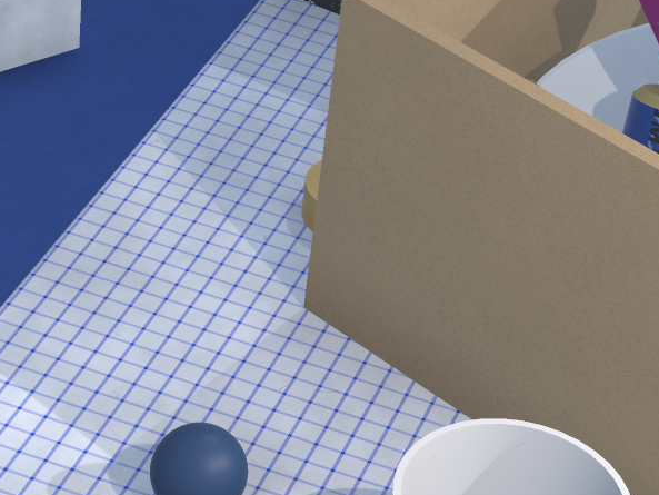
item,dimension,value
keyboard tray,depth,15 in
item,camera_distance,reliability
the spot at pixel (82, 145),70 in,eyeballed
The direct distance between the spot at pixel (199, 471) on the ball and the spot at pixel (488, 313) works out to 6 in.
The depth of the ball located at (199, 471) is 35 in.
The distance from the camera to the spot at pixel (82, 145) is 88 in.
